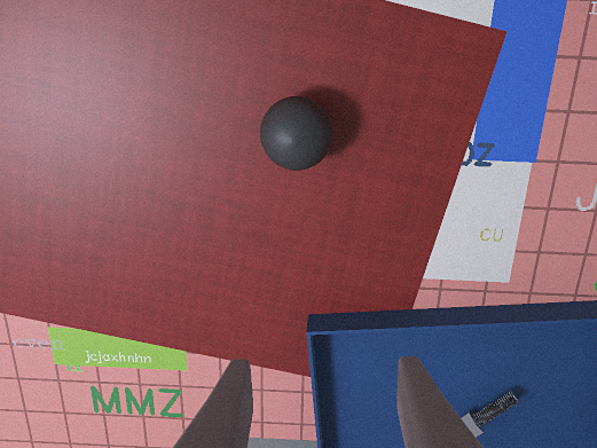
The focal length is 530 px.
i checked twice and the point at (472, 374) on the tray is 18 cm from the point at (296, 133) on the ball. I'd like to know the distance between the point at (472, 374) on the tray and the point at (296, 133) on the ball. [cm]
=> 18cm
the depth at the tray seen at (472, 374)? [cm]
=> About 30.7cm
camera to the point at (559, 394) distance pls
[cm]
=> About 30.9cm
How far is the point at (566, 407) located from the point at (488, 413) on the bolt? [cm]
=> About 5cm
